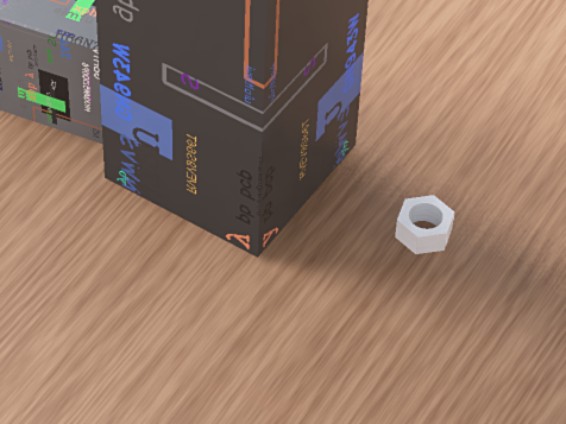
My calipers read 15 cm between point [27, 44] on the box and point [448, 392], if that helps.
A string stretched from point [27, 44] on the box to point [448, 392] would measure 15 cm.
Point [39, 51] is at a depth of 54.6 cm.
